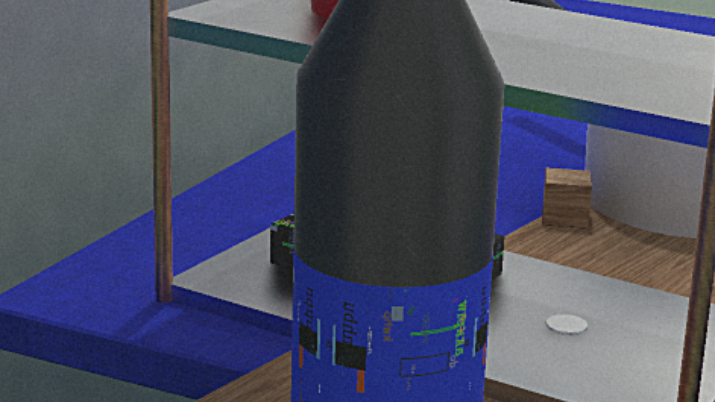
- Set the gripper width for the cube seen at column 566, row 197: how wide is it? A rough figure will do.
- Approx. 0.03 m
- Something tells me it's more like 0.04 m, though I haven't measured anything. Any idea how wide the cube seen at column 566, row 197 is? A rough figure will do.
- Approx. 0.03 m
